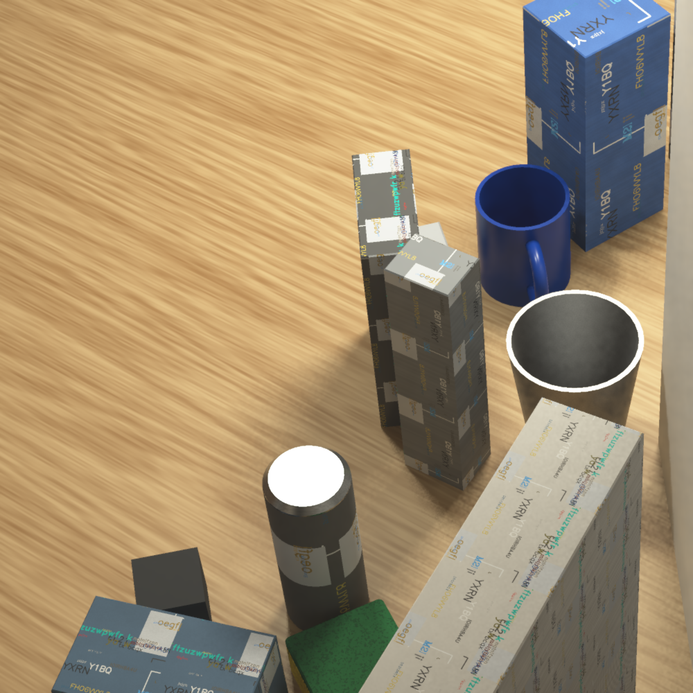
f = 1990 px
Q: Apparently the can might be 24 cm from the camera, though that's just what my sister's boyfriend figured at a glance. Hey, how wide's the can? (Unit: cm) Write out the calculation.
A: Depth ~ 119.8 cm
Edge pixels: (273, 543), (358, 527)
Apparent span = sqrt((358 - 273)**2 + (543 - 527)**2) = 86 px
Actual span = depth * apparent span / focal length = 119.8 * 86 / 1990 = 5.2 cm
